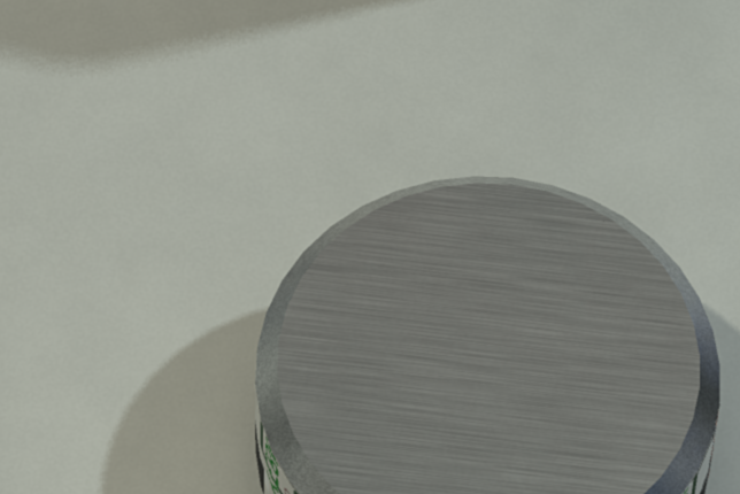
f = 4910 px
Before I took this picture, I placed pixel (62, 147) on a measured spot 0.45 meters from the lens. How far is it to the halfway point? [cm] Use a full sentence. Going by the figure you gave, it's 22.5 cm.
